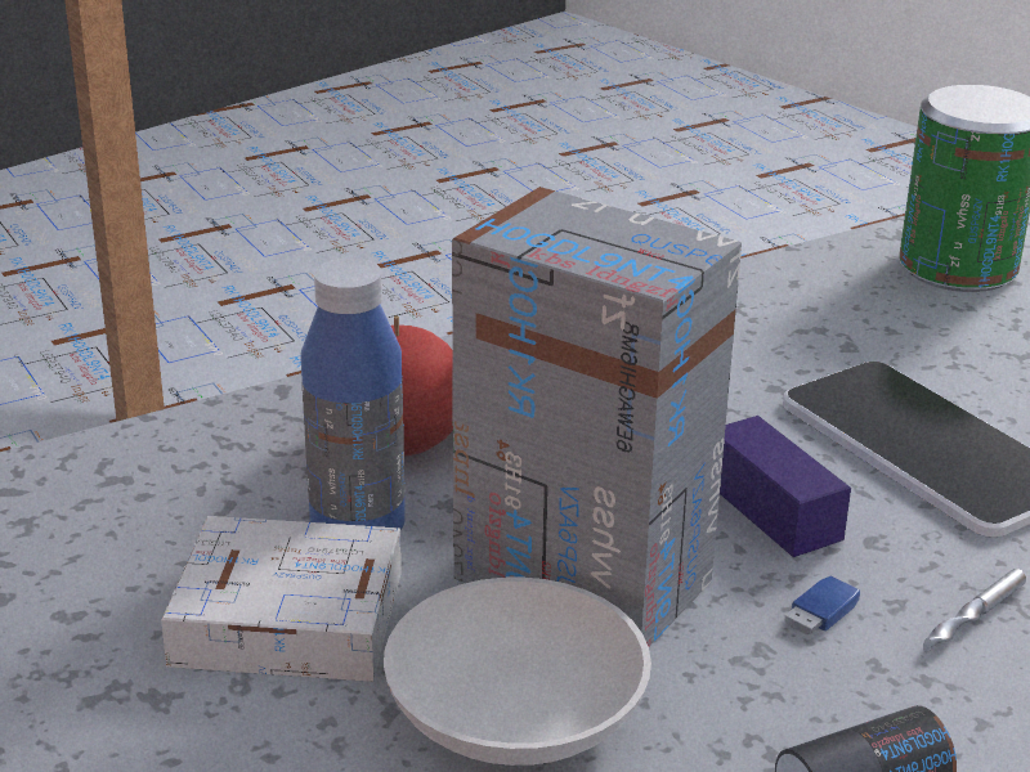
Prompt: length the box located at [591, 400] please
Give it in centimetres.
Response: 16.4

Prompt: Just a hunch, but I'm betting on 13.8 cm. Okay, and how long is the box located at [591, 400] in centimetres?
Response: 16.4

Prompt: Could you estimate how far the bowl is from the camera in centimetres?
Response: 70.8

